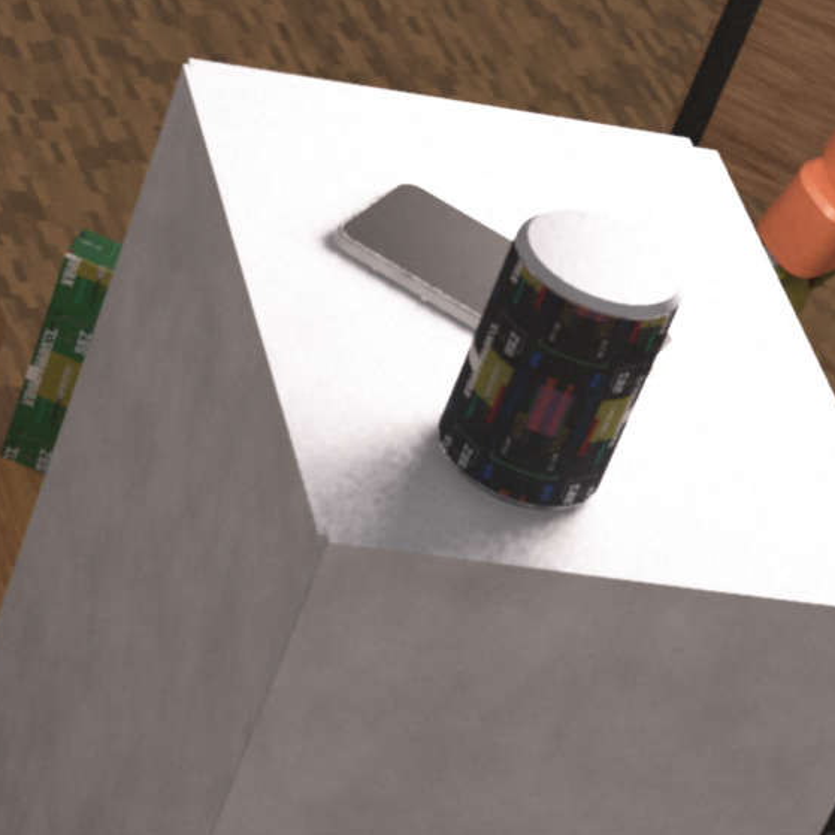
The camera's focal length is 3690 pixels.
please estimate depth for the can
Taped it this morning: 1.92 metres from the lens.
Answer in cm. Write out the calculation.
Depth ≈ 192.0 cm (given)
There's nothing to calculate: the depth is 192.0 cm.
